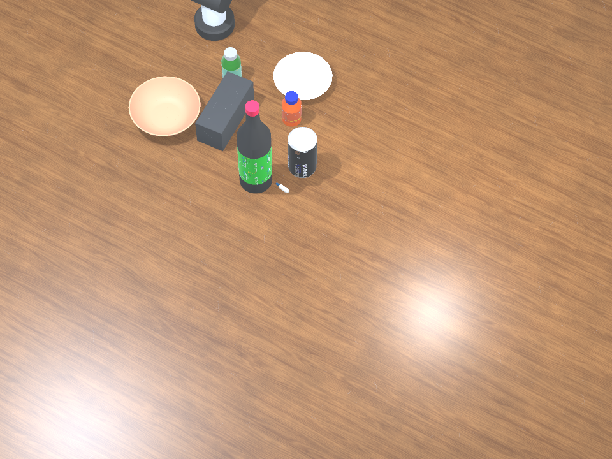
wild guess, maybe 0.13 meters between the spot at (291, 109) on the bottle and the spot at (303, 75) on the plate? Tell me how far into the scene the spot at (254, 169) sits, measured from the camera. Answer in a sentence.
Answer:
The spot at (254, 169) is at a depth of 3.24 meters.
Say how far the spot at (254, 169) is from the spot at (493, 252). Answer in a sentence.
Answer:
The straight-line distance between the spot at (254, 169) and the spot at (493, 252) is 0.57 meters.
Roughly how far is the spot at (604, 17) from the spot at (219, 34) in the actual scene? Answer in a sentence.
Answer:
The distance from the spot at (604, 17) to the spot at (219, 34) is 0.95 meters.
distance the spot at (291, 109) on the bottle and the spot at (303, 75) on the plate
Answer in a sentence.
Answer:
Taking depth into account, the spot at (291, 109) on the bottle and the spot at (303, 75) on the plate are 0.16 meters apart.
